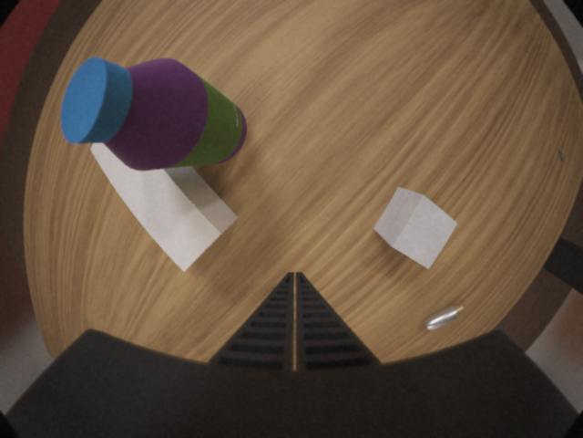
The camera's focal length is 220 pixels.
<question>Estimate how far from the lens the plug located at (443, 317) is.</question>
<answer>185 mm</answer>
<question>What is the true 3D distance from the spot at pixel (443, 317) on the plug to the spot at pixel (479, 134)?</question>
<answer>199 mm</answer>
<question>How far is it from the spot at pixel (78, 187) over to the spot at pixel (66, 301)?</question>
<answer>290 mm</answer>
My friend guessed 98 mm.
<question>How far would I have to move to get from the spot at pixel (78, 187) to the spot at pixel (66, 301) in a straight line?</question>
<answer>290 mm</answer>
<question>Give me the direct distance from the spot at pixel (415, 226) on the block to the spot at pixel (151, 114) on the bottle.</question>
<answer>160 mm</answer>
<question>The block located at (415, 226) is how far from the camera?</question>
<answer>133 mm</answer>
